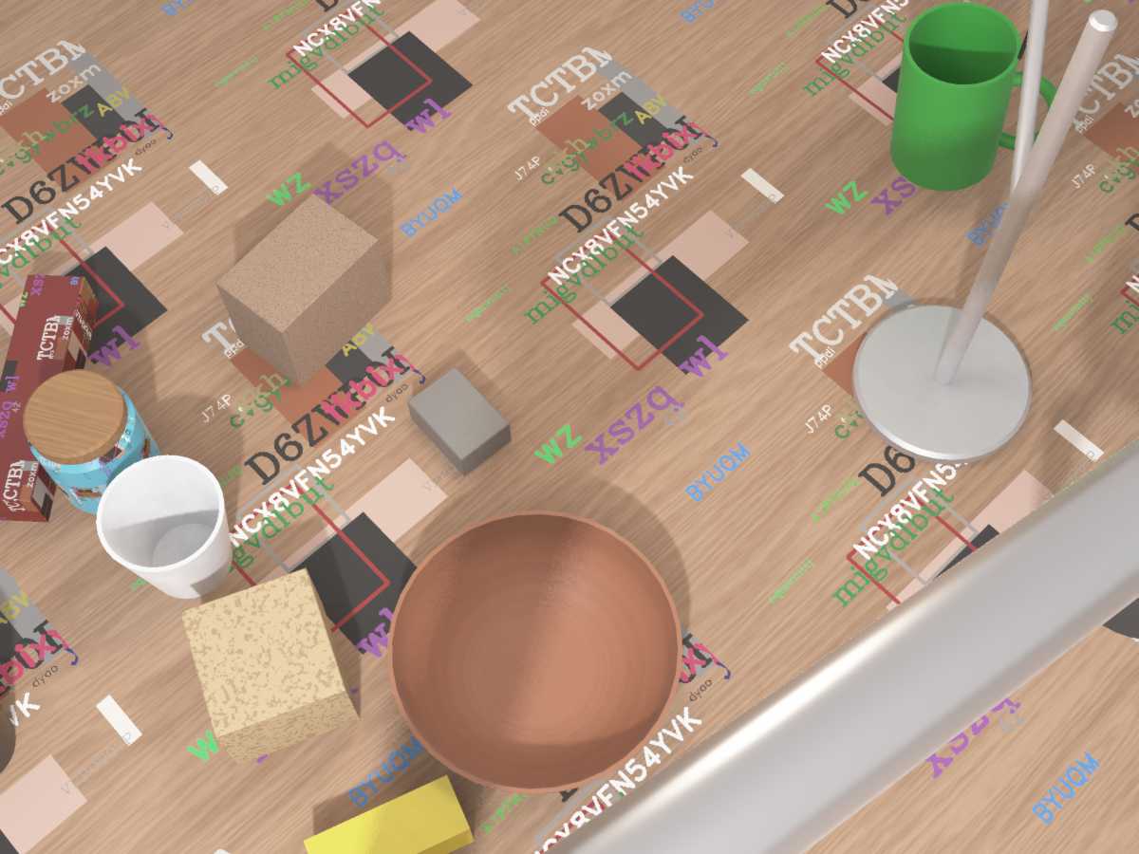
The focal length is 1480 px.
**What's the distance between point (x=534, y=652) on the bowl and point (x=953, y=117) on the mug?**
46 centimetres

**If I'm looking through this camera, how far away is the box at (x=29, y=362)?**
107.2 centimetres

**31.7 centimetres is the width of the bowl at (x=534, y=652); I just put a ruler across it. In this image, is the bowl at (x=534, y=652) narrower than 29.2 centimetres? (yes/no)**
No

